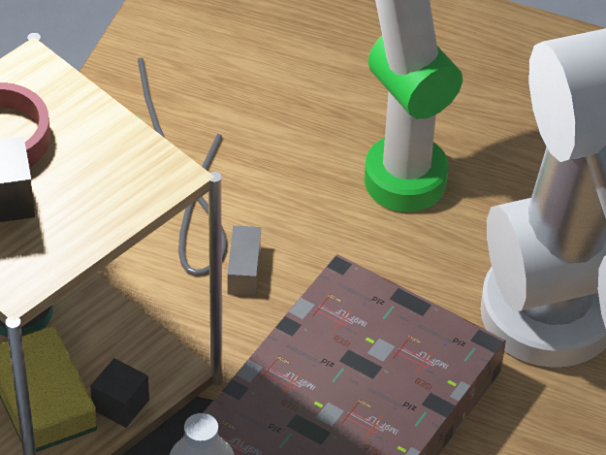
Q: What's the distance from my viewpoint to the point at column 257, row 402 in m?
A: 2.1
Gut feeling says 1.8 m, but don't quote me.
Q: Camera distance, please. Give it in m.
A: 2.1
